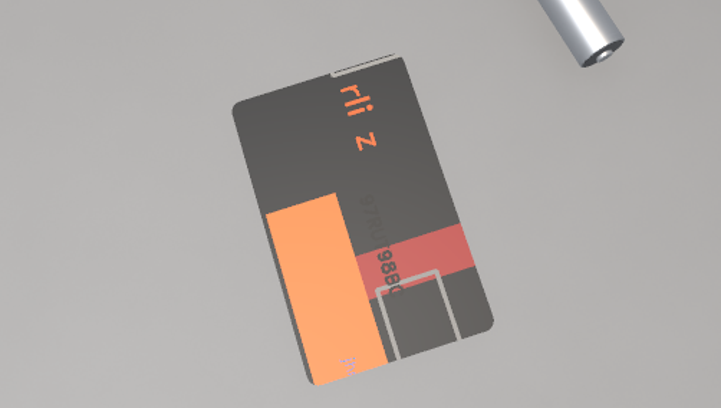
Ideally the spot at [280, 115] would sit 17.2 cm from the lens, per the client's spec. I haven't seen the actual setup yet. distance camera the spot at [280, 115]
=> 21.7 cm.
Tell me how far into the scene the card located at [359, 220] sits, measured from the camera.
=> 20.9 cm.
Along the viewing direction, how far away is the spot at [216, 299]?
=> 20.8 cm.
